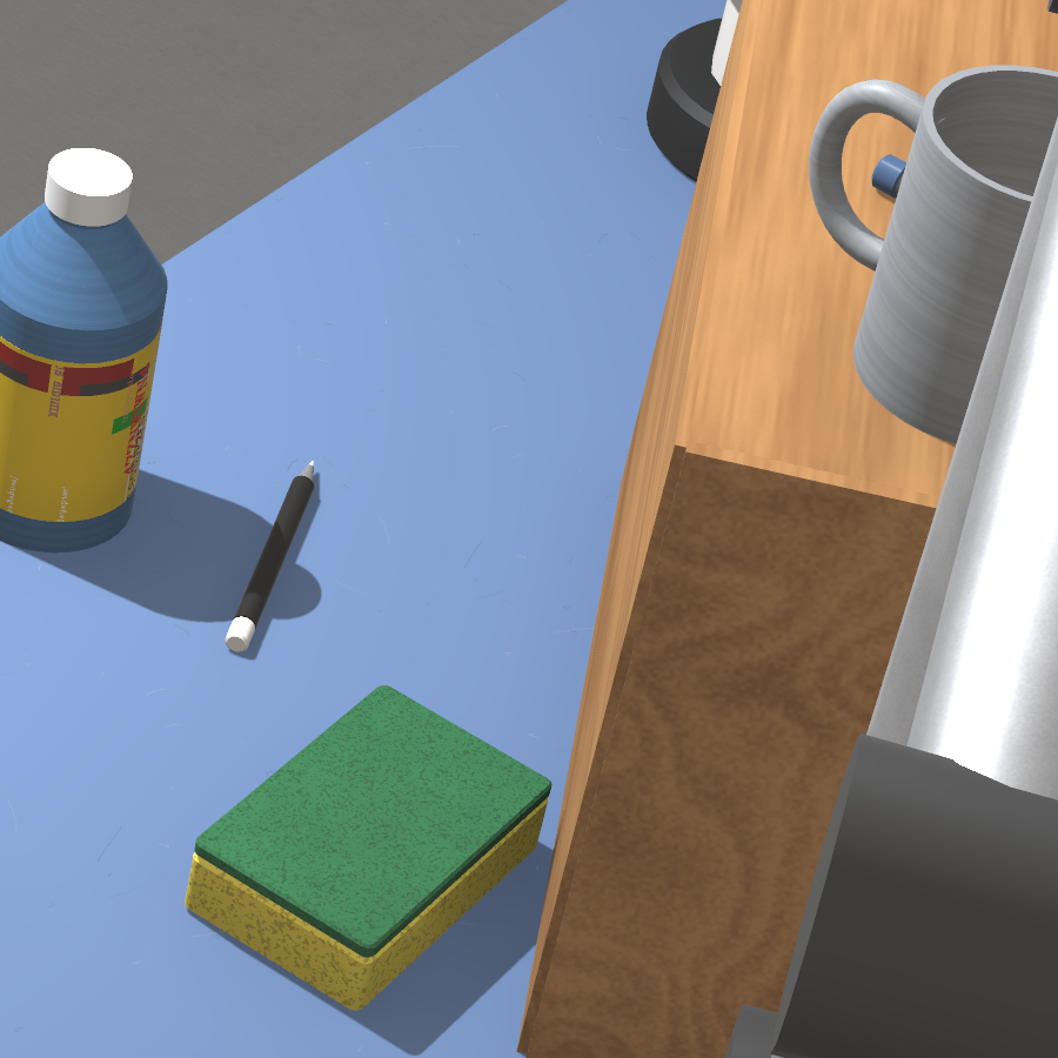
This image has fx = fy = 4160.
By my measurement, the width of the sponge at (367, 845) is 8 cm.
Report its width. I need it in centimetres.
8 cm
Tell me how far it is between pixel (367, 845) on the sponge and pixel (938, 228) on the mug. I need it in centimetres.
about 32 cm
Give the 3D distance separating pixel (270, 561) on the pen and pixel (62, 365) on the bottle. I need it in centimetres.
about 12 cm
